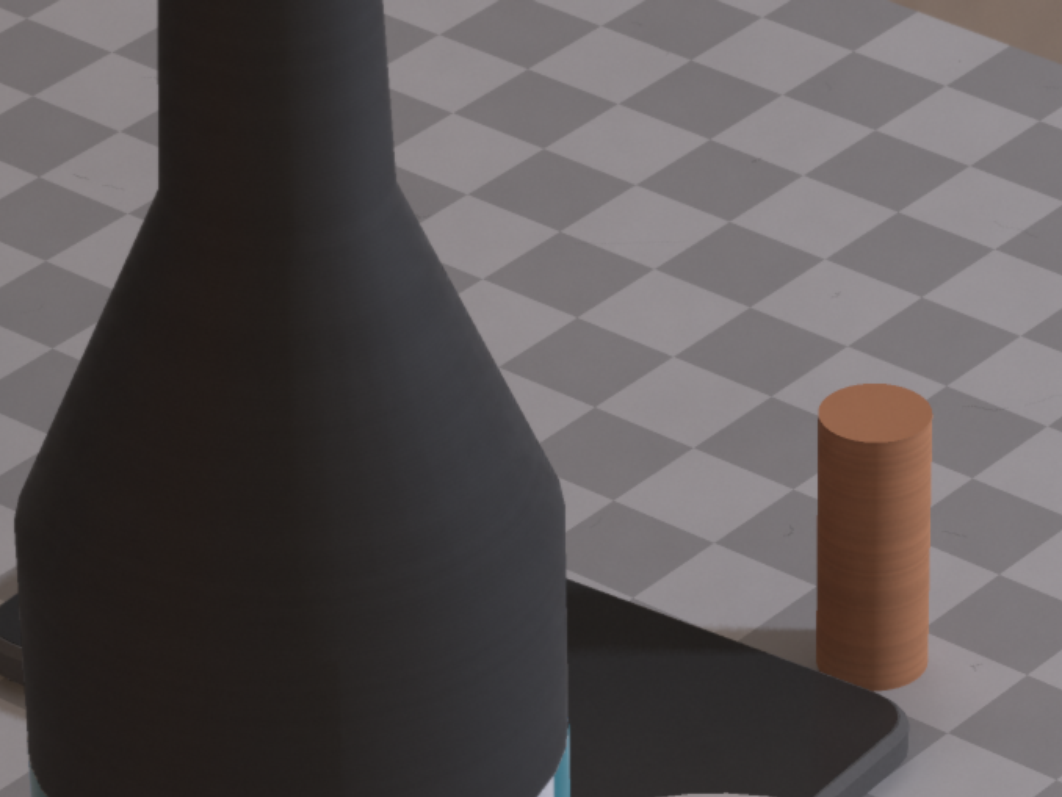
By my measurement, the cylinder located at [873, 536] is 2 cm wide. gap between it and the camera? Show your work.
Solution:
Real span = 2.0 cm, as given
Opposite edges: (818, 536), (929, 537)
Span in the image = √((929 − 818)² + (537 − 536)²) = 111 px
Focal length ≈ 7220 px
Distance = focal length × real span ÷ span in the image = 7220 × 2.0 ÷ 111 = 130.1 cm
